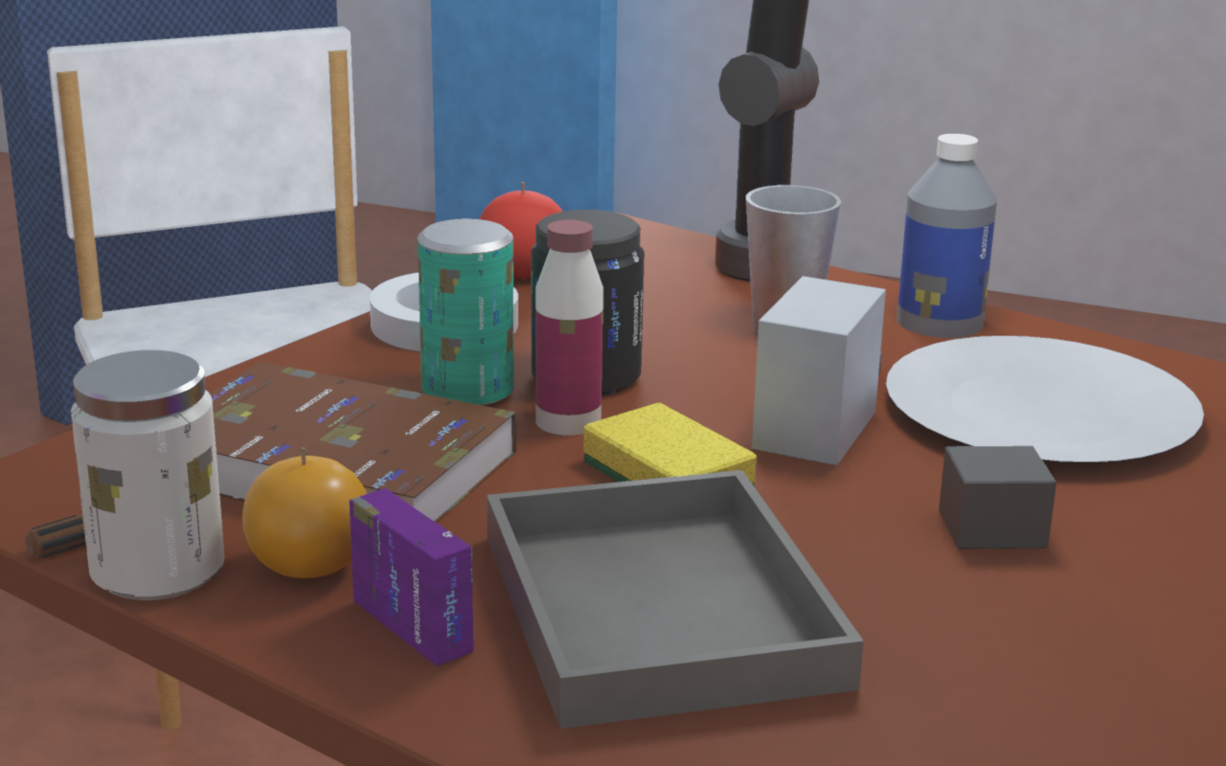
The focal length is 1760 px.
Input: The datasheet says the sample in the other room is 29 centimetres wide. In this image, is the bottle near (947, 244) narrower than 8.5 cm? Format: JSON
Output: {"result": true}
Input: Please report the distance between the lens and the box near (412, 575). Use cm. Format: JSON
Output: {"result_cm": 93.4}
